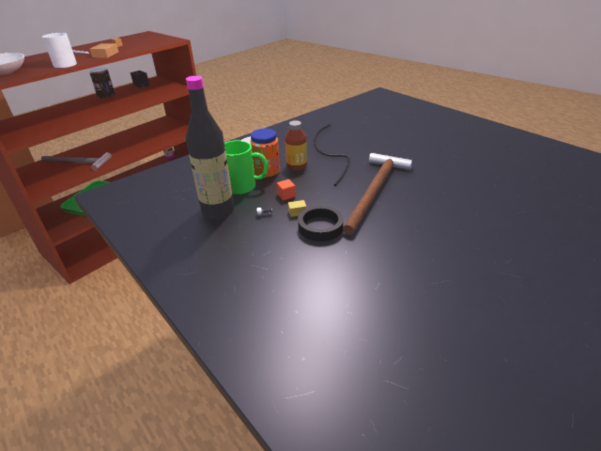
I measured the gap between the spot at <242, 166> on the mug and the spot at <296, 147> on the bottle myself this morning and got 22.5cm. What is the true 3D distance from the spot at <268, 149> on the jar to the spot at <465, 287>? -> Measured point to point, the spot at <268, 149> on the jar and the spot at <465, 287> are 76cm apart.
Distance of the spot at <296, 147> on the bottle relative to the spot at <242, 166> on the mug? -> Measured in 3D, the distance from the spot at <242, 166> on the mug to the spot at <296, 147> on the bottle is 22.5cm.
